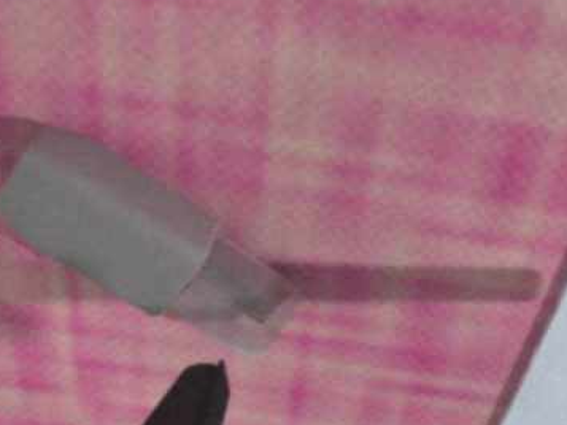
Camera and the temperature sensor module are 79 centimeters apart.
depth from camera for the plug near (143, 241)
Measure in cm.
10.3 cm.

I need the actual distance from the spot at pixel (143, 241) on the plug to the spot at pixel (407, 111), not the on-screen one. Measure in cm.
It comes to 3.8 cm.

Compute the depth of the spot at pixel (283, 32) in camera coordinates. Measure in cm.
Looks like 9.8 cm.

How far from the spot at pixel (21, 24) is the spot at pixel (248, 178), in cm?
Around 3.3 cm.

